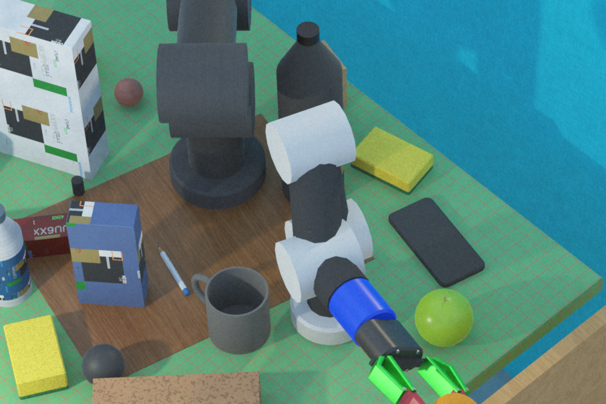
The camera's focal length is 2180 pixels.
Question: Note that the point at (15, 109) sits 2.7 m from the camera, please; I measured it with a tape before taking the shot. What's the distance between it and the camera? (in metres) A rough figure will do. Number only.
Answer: 2.7

